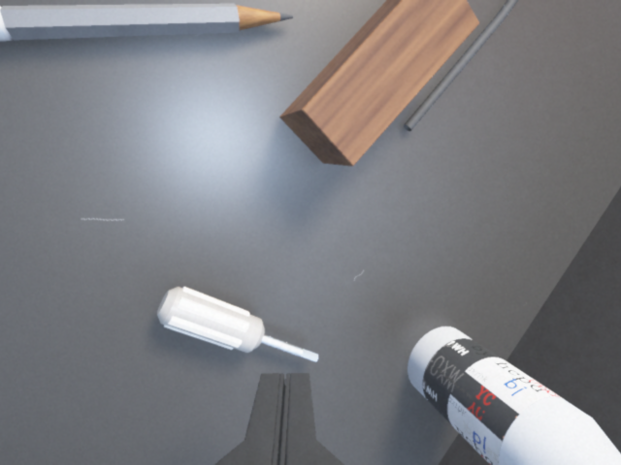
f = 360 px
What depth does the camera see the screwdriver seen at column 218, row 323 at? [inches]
6 inches

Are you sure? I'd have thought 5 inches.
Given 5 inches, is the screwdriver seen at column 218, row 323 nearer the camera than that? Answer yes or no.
no

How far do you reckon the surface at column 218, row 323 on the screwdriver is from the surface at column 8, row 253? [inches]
3 inches

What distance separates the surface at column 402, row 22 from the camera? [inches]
5 inches

